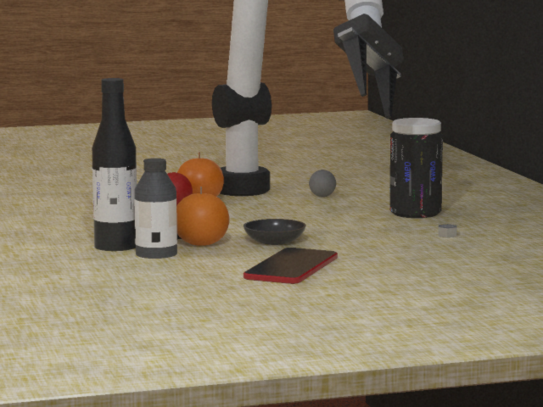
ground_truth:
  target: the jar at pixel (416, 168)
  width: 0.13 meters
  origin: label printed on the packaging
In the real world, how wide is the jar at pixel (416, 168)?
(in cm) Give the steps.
Real span: about 13.0 cm (given)
There's nothing to calculate: the width is 13.0 cm.
